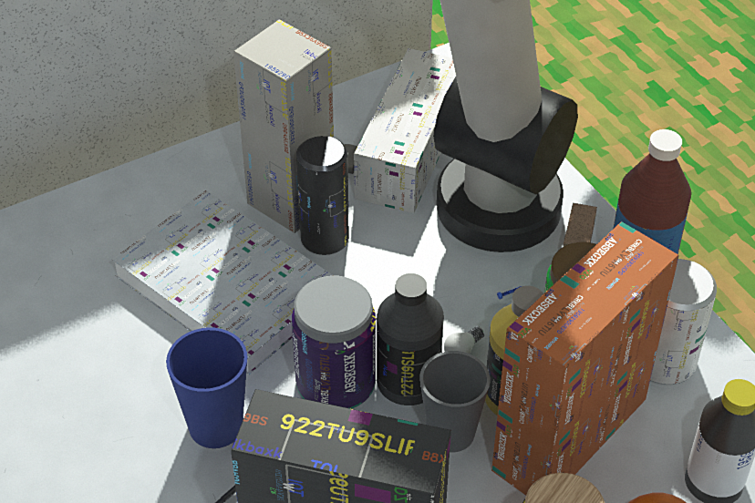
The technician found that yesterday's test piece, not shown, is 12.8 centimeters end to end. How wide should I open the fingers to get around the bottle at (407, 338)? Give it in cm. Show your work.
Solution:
Distance from the camera ≈ 133.6 cm
Endpoints: (377, 338), (442, 338)
Span in the image = 442 - 377 = 65 px
Focal length ≈ 1410 px
Real span = distance from the camera · span in the image / focal length = 133.6 · 65 / 1410 = 6.2 cm
